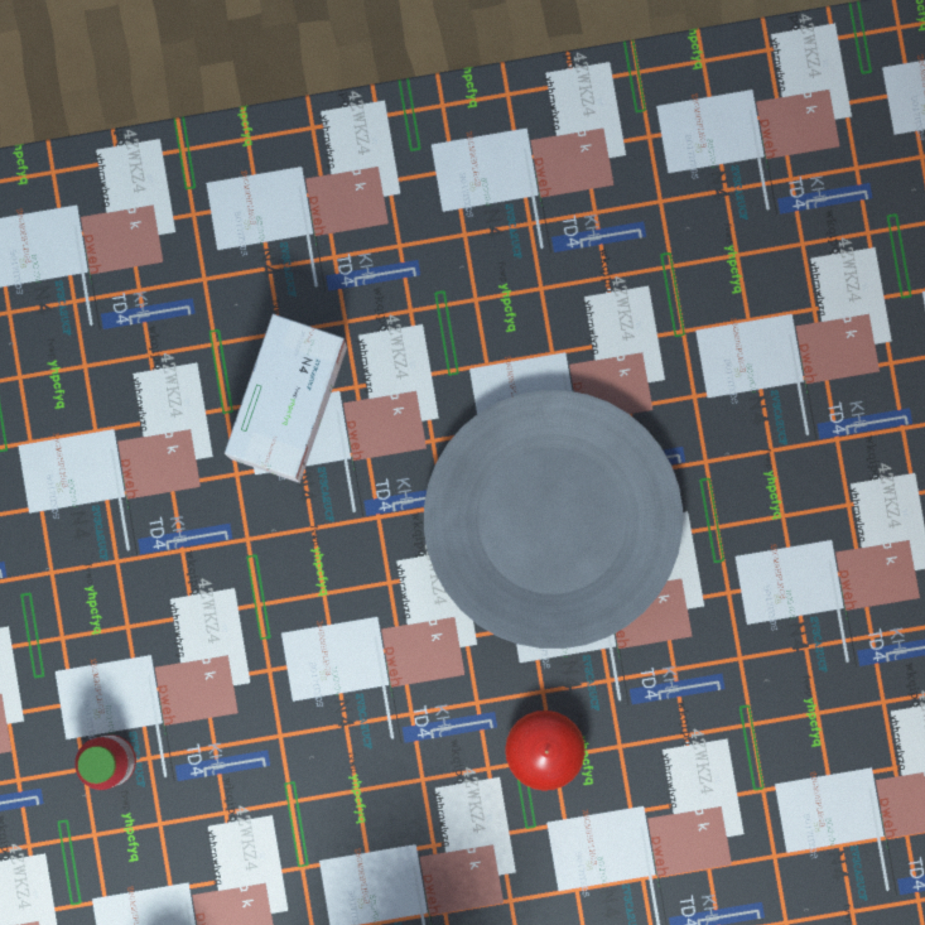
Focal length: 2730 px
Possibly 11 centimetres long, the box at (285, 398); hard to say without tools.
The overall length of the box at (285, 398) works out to 12 centimetres.
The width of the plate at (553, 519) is 22 centimetres.
